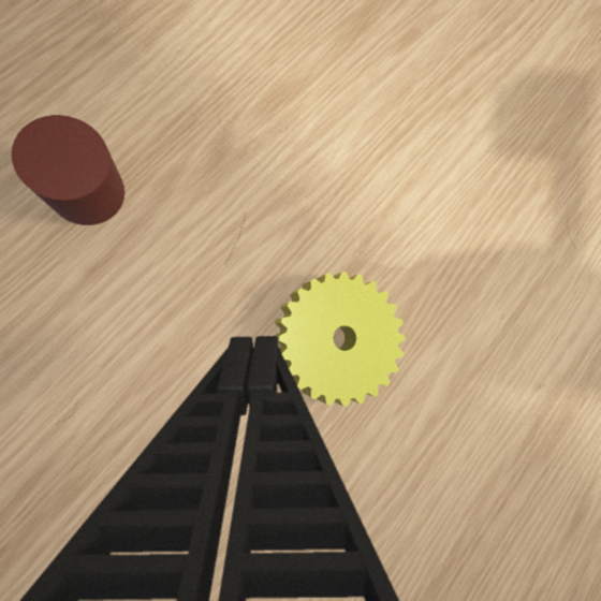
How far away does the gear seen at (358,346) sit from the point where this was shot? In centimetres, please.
~16.2 cm
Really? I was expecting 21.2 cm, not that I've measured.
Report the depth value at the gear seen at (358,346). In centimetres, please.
~16.2 cm
